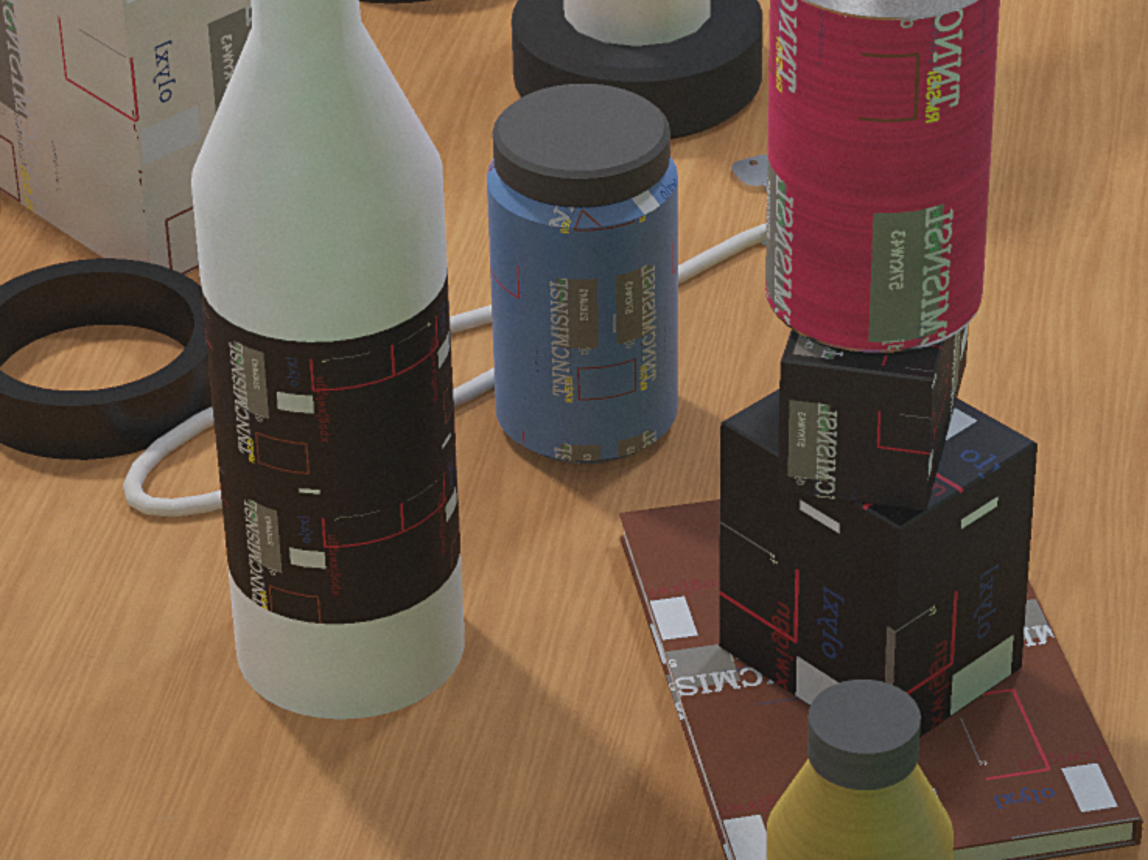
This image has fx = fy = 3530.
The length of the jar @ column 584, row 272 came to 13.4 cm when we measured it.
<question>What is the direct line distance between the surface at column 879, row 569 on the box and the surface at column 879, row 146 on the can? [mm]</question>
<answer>146</answer>
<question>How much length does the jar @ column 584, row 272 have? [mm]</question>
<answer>134</answer>
